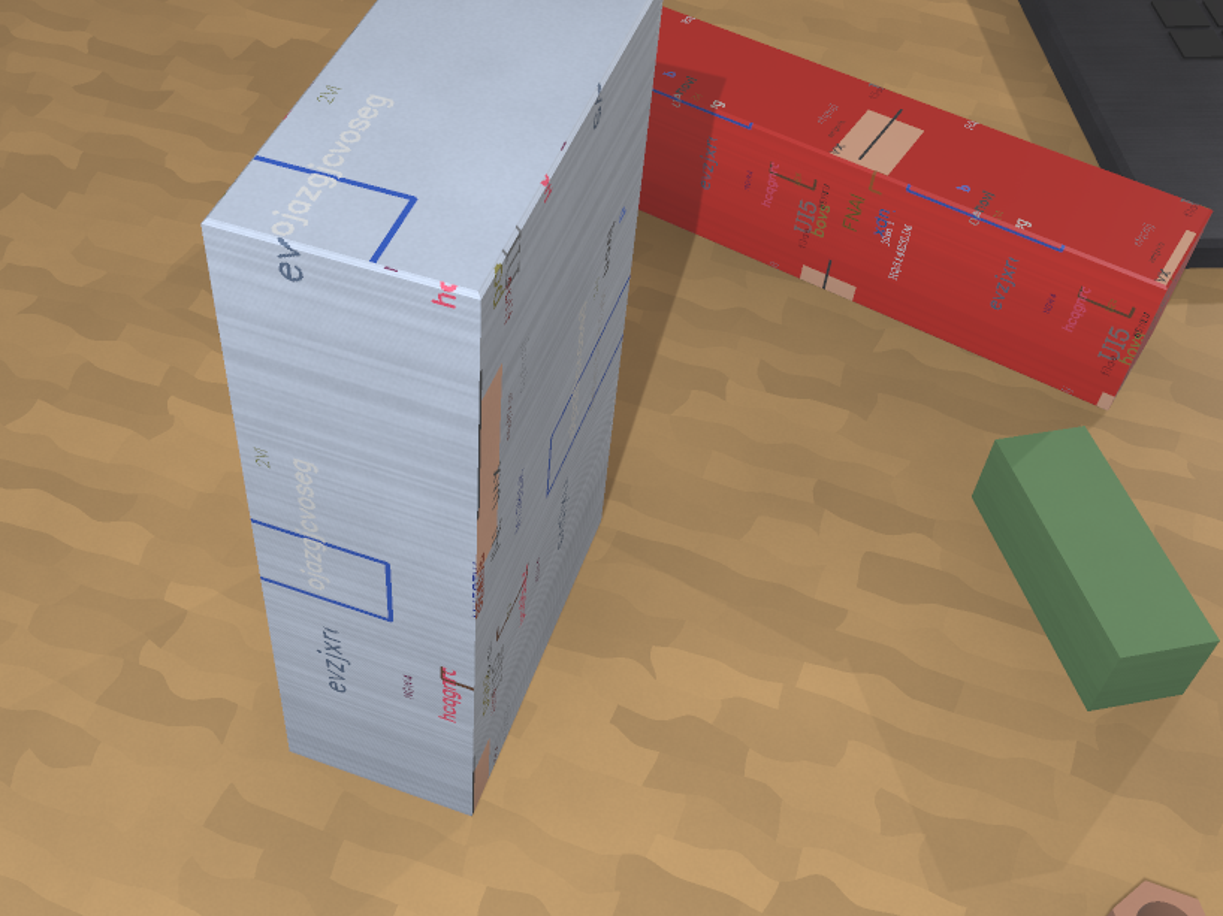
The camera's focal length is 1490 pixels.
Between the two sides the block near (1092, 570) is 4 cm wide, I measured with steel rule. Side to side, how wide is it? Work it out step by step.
True size ≈ 4.0 cm (from the question)
Answer: 4.0 cm
